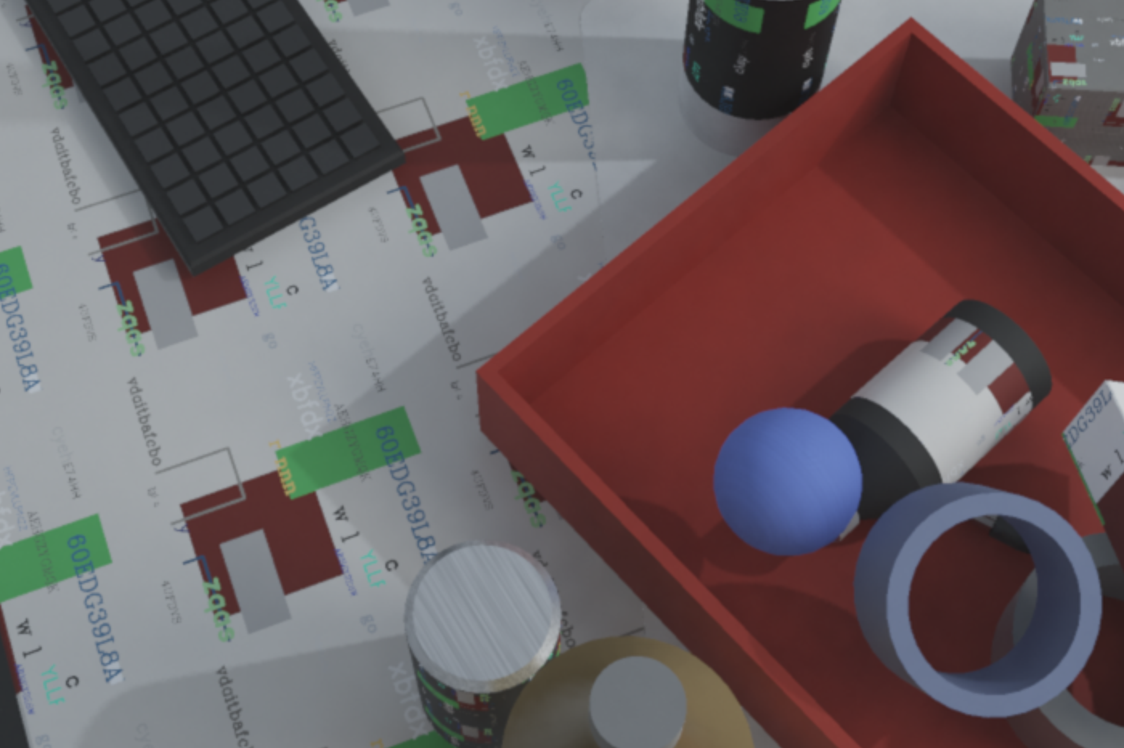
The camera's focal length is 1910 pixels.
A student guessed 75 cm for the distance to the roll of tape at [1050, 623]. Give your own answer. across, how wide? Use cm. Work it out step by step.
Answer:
Depth ≈ 82.3 cm
Edges: (858, 559), (1095, 638)
Span in pixels = √((1095 − 858)² + (638 − 559)²) = 250 px
Physical span = depth × span in pixels ÷ focal length = 82.3 × 250 ÷ 1910 = 10.8 cm
